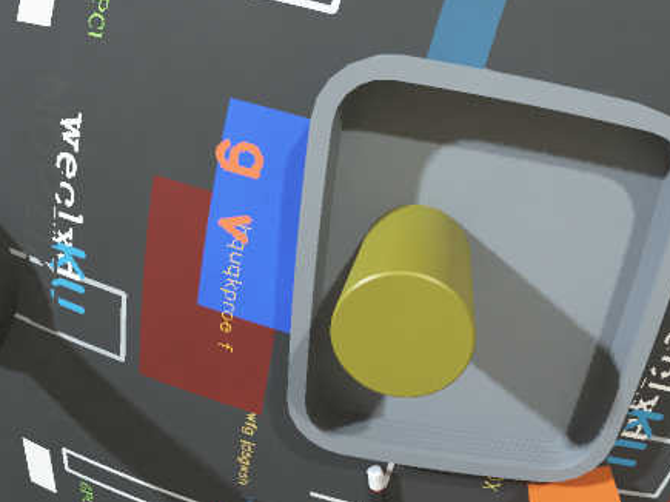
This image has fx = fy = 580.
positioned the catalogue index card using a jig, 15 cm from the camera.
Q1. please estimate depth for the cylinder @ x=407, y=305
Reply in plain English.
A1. Close to 16.3 cm.

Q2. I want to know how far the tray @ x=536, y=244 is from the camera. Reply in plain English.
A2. I'd say 21.6 cm.

